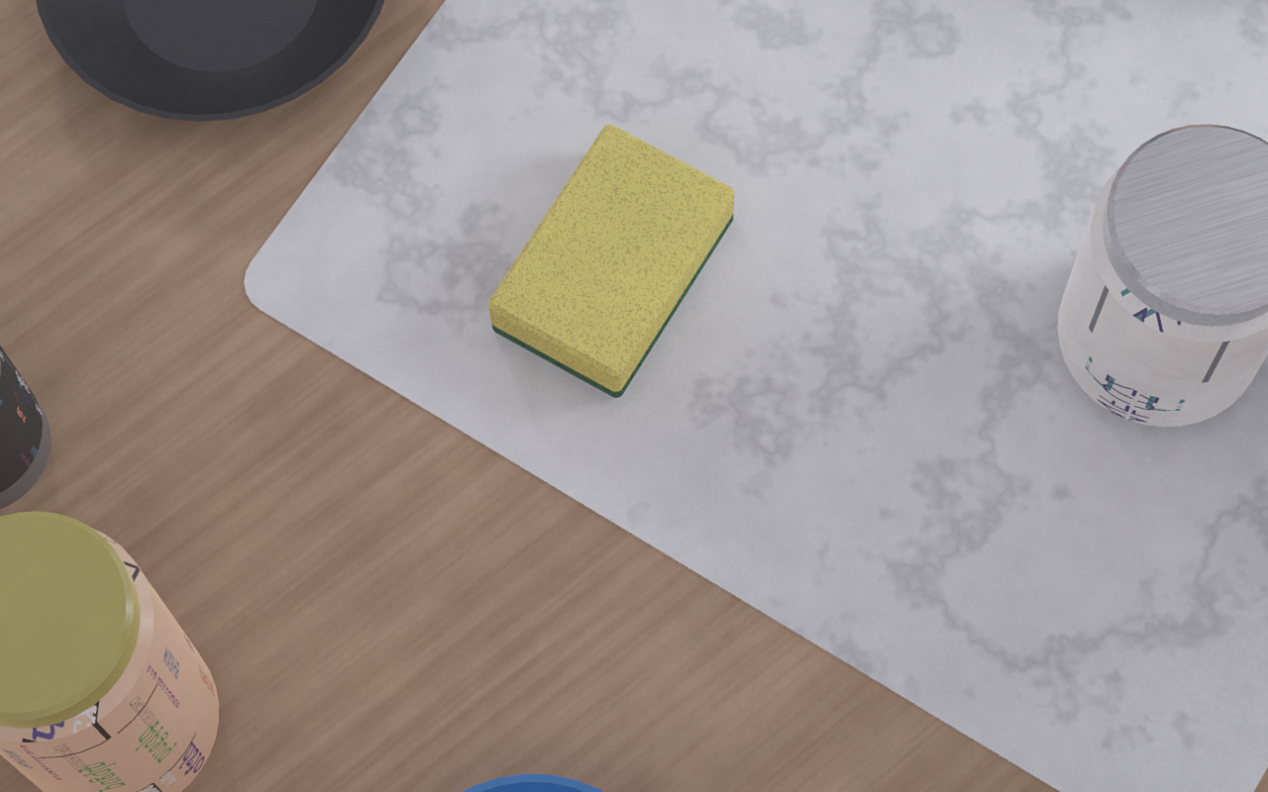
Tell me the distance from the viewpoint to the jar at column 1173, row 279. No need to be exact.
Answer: 35 inches
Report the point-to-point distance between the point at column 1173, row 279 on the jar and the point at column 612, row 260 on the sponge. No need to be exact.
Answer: 9 inches
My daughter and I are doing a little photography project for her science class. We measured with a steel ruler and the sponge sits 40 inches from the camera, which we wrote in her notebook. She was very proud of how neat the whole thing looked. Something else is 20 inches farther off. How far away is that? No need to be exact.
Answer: 60 inches
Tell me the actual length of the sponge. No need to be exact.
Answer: 4 inches
